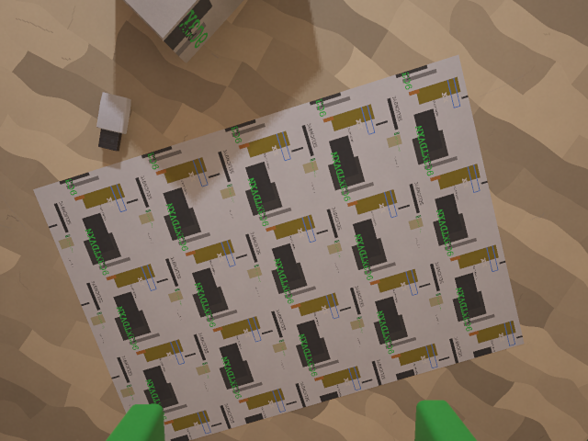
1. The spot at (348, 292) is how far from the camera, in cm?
26.1 cm, roughly.
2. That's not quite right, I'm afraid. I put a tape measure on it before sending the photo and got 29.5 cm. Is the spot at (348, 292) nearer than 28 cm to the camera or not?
No
